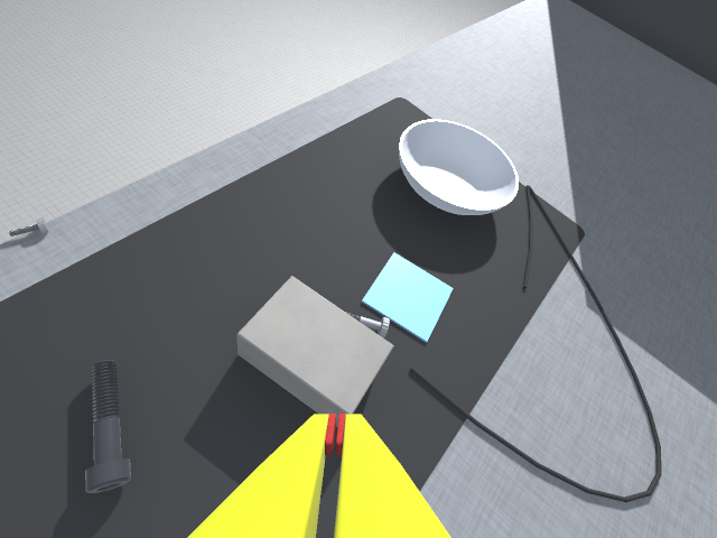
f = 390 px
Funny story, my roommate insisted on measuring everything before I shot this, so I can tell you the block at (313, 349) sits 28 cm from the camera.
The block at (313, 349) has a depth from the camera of 28 cm.
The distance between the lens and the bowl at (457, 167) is 50 cm.
